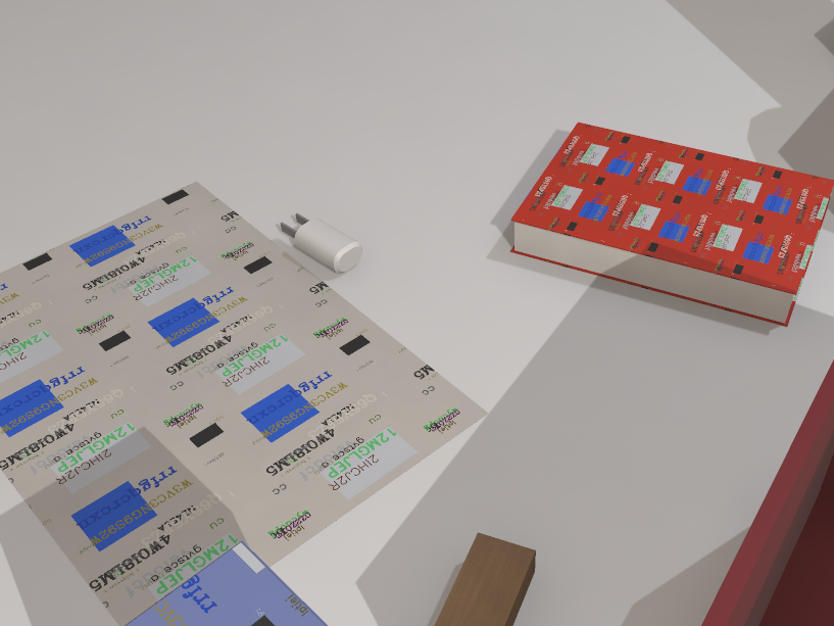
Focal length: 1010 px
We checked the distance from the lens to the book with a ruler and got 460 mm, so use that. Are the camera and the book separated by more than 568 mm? no
